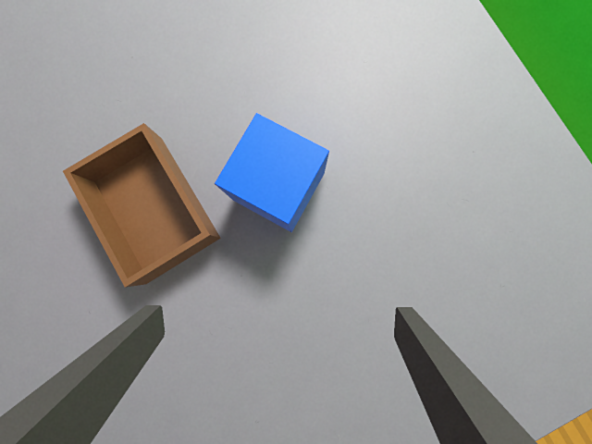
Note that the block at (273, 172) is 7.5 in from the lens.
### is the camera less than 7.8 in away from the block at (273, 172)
Yes

